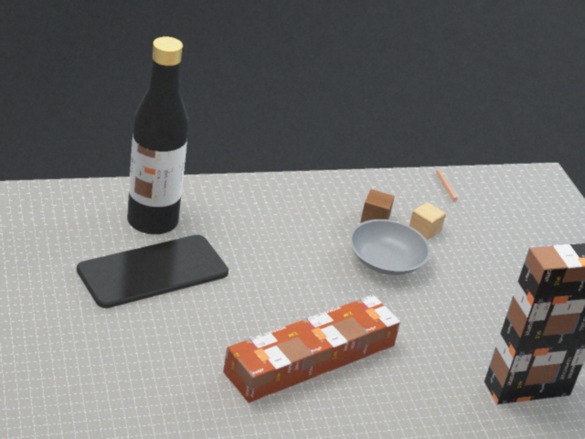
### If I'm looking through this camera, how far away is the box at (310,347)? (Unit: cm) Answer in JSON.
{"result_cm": 116}

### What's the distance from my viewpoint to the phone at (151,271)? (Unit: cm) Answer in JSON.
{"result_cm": 126.3}

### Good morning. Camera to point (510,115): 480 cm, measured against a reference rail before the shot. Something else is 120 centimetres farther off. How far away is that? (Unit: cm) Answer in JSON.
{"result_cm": 600}

